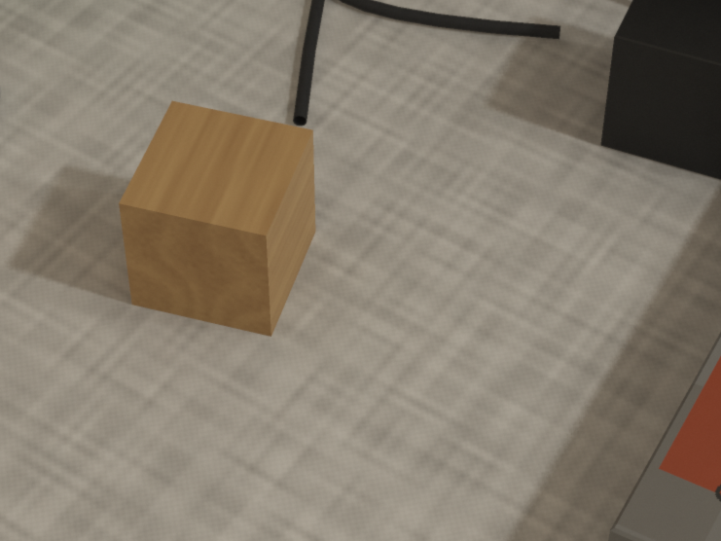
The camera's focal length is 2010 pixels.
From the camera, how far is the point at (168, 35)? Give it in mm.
629 mm
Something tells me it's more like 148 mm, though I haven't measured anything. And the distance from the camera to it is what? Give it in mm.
629 mm
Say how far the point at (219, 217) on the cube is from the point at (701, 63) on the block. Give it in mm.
143 mm
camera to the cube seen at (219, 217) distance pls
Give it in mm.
521 mm
